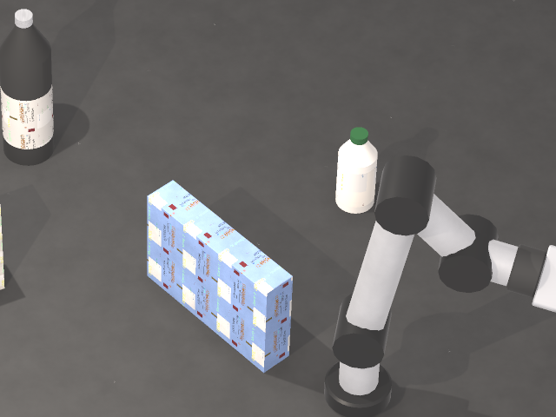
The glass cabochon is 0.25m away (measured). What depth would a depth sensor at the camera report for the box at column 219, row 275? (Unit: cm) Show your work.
Real span: about 30.6 cm
Opposite edges: (147, 215), (289, 334)
Span in pixels = sqrt((289 - 147)^2 + (334 - 215)^2) = 185 px
Focal length: about 3120 px
Depth = focal length * real span / span in pixels = 3120 * 30.6 / 185 = 516.1 cm
